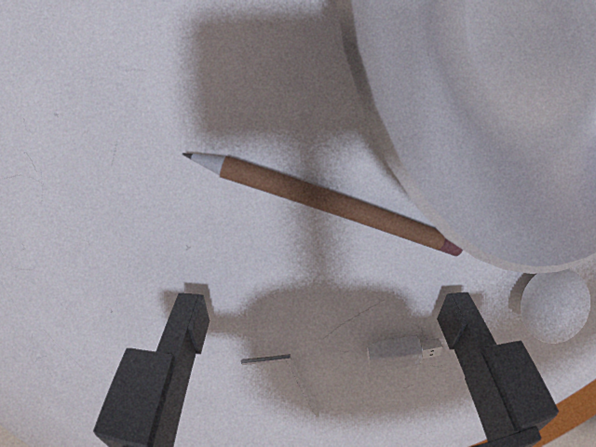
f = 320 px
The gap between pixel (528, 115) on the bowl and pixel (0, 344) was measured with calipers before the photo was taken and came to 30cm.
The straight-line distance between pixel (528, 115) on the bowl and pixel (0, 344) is 30cm.
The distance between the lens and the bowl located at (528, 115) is 6.7cm.
